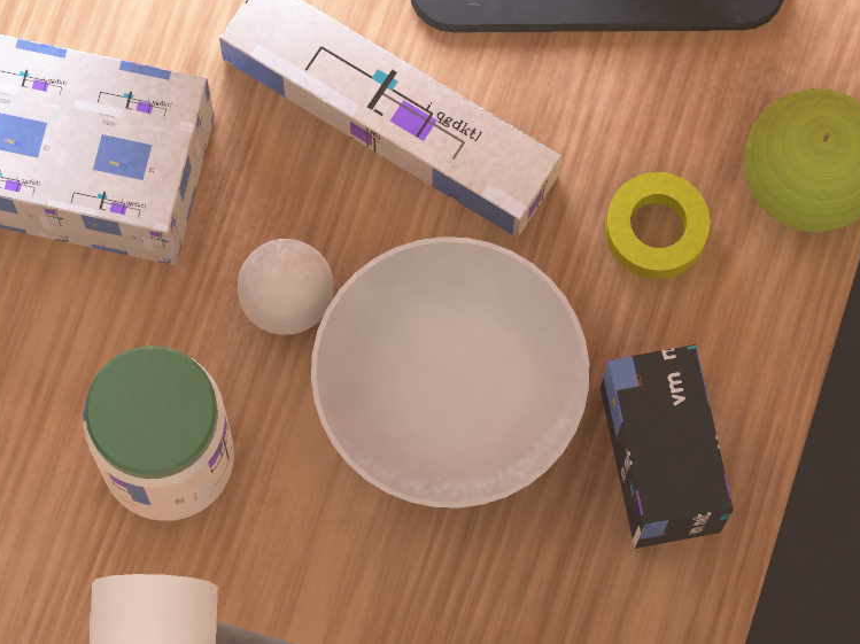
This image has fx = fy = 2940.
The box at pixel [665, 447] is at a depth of 5 feet.
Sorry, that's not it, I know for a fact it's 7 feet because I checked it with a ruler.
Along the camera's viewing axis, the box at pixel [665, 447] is 7 feet out.
